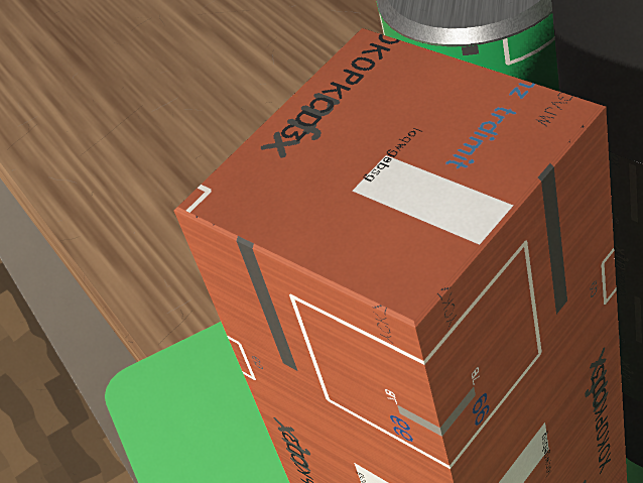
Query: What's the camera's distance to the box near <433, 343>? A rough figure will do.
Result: 24 cm
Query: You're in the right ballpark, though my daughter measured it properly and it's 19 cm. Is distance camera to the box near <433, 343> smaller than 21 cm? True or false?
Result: true
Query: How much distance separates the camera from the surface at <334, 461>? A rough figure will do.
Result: 25 cm
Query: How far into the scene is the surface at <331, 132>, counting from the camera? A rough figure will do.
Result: 22 cm
